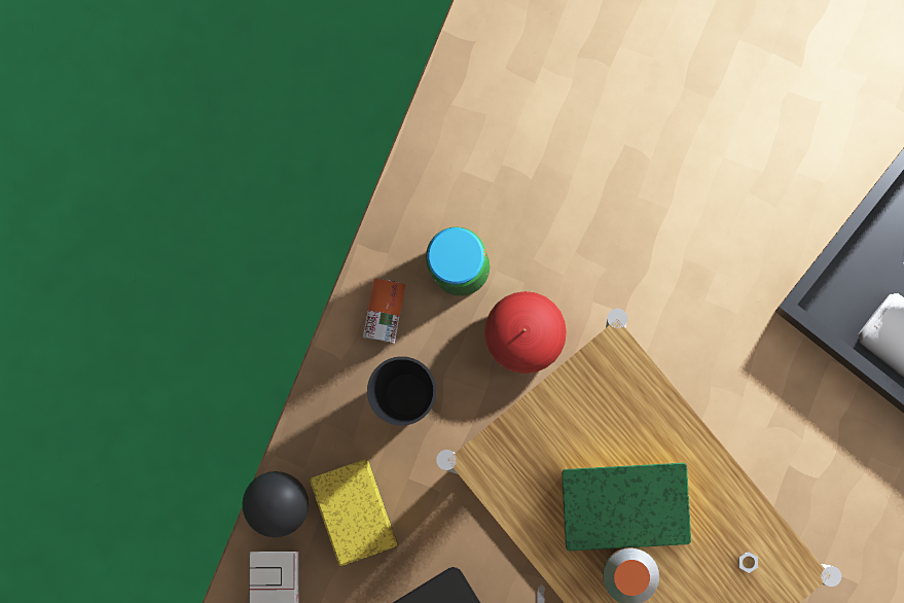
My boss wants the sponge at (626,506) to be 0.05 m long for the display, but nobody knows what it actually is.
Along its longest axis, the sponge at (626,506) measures 0.11 m.
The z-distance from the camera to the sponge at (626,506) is 2.75 m.
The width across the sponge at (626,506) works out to 0.07 m.
